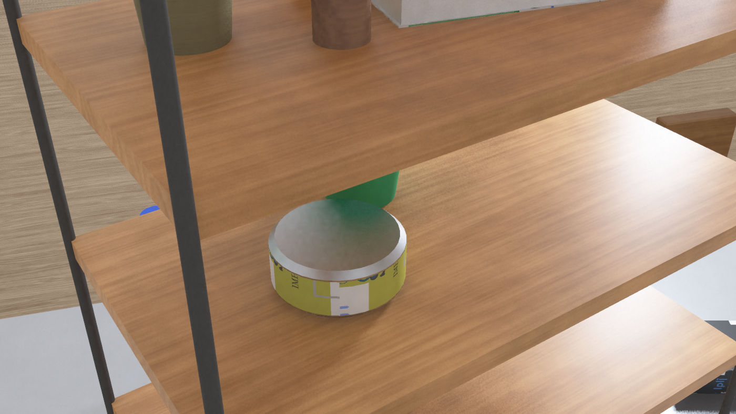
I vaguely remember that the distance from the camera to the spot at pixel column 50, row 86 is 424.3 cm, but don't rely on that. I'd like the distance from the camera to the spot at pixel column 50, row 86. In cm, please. Roughly 333.3 cm from the viewpoint.
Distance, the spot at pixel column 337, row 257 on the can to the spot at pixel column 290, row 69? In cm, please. That's roughly 12.3 cm.
